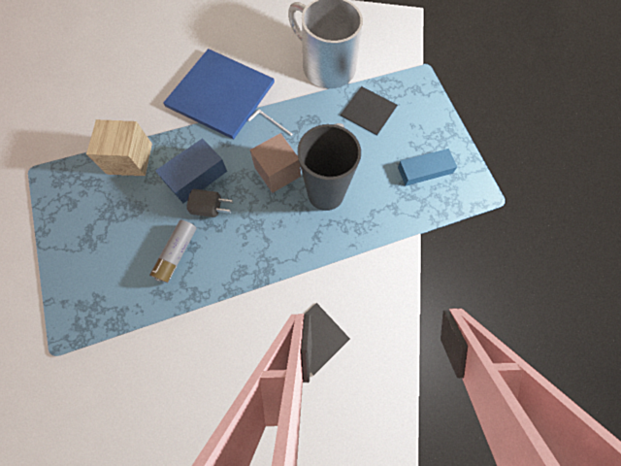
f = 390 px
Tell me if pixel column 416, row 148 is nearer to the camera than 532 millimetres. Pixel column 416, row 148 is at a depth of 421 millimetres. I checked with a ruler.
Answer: yes
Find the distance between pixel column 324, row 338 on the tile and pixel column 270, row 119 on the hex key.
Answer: 242 millimetres
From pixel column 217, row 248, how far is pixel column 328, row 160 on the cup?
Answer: 137 millimetres
